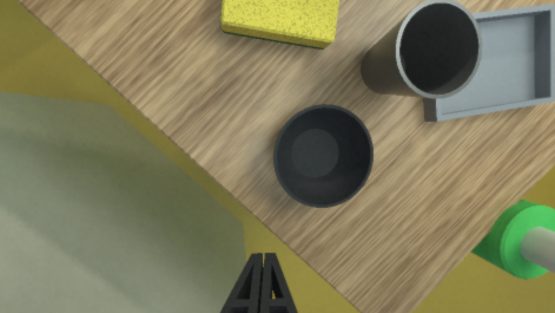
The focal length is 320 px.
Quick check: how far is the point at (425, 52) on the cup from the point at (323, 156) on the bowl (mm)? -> 134 mm.
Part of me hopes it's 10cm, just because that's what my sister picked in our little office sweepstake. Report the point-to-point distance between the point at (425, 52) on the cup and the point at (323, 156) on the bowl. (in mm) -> 134 mm.
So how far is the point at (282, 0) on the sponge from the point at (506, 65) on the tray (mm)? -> 254 mm.
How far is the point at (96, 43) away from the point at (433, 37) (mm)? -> 290 mm.
